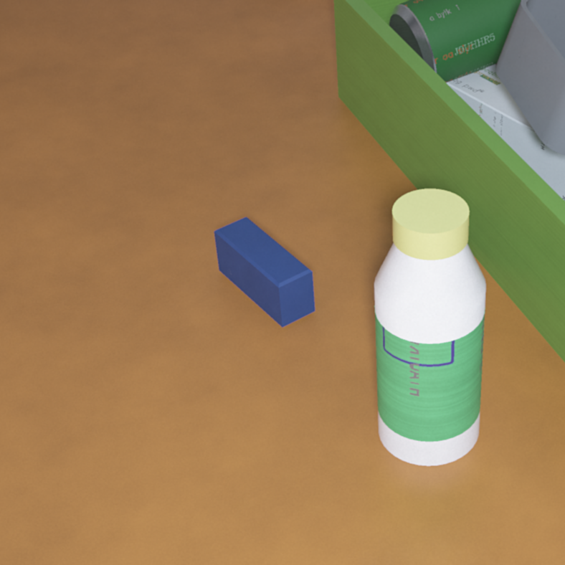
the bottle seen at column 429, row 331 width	44 mm
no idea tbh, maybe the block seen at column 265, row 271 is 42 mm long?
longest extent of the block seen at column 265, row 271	65 mm
